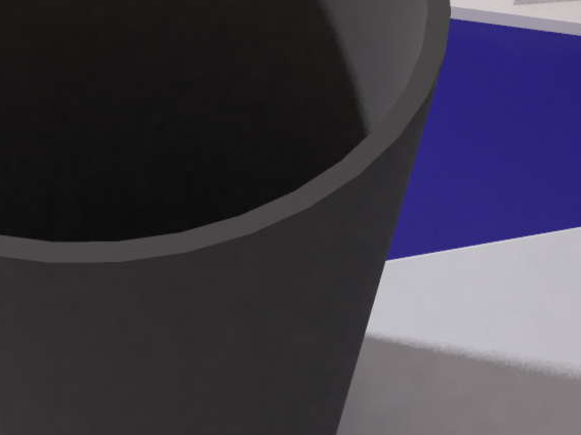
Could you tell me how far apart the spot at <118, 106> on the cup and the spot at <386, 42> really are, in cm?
Roughly 6.2 centimetres in a straight line.
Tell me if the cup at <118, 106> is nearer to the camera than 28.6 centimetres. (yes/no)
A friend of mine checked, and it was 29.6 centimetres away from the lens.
no
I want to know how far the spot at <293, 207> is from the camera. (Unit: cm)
It's 20 centimetres away.
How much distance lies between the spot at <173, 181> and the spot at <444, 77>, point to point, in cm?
Straight line: 121.5 centimetres.
